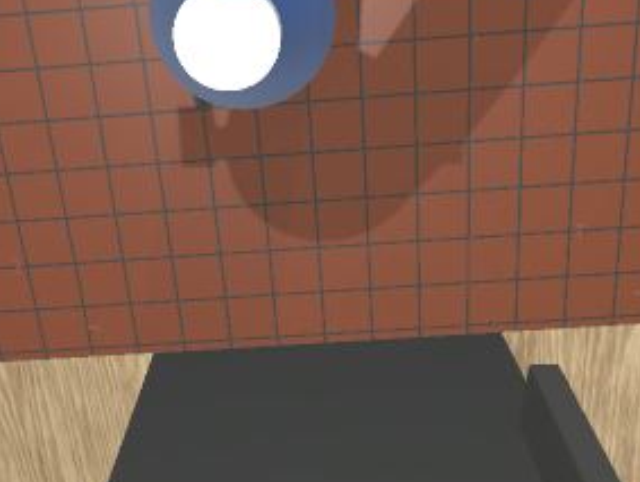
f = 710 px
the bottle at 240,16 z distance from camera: 0.19m.
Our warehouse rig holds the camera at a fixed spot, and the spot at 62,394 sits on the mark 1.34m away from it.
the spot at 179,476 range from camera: 0.91m.
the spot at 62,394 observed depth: 1.34m.
